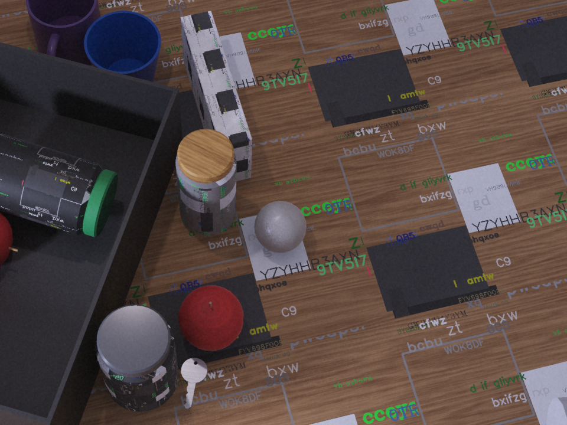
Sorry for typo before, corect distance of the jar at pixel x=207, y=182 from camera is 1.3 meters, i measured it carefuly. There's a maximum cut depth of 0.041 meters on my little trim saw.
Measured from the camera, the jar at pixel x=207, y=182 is 1.3 meters away.
